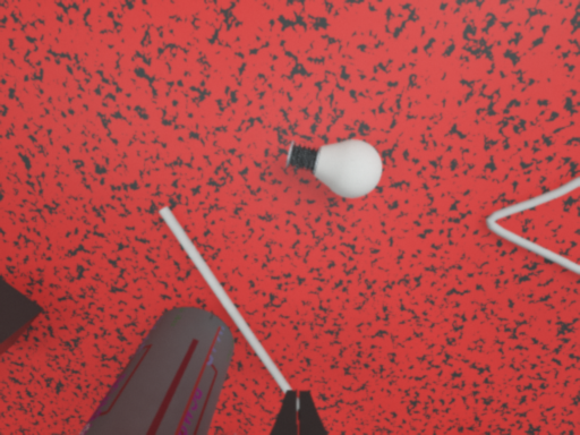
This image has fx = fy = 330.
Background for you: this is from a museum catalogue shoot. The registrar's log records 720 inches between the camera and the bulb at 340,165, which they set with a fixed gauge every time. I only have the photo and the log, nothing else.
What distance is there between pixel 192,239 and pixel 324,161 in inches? 3.6 inches
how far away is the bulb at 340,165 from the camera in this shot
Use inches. It looks closer to 5.7 inches, so I'd double-check that 720 inches.
